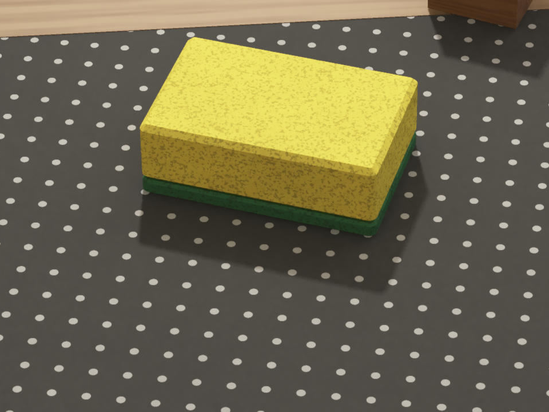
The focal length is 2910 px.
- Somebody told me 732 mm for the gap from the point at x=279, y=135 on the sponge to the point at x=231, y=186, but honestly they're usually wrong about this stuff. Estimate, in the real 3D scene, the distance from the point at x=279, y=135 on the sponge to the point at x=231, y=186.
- 26 mm
